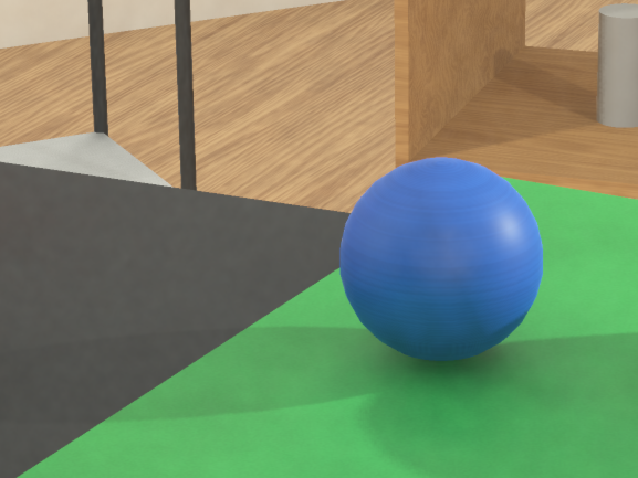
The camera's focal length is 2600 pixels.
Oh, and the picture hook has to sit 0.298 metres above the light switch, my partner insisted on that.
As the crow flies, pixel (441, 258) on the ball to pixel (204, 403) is 0.068 metres.
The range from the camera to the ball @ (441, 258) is 0.628 metres.
